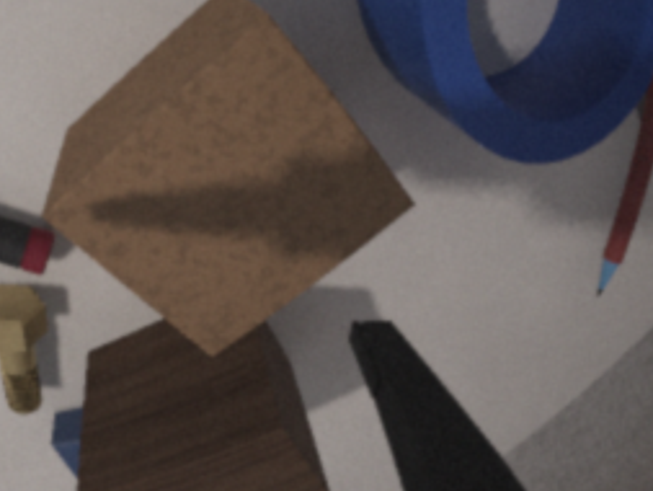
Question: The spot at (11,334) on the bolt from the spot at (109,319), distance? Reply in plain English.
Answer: Measured in 3D, the distance from the spot at (11,334) on the bolt to the spot at (109,319) is 4.5 cm.

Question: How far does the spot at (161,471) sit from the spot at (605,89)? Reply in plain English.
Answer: The distance from the spot at (605,89) to the spot at (161,471) is 18.8 cm.

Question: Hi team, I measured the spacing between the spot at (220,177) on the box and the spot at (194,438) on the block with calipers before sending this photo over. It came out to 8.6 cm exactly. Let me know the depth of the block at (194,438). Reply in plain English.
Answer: The distance between the lens and the block at (194,438) is 16.6 cm.

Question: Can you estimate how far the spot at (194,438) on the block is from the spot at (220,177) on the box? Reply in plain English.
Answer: A string stretched from the spot at (220,177) on the box to the spot at (194,438) on the block would measure 8.6 cm.

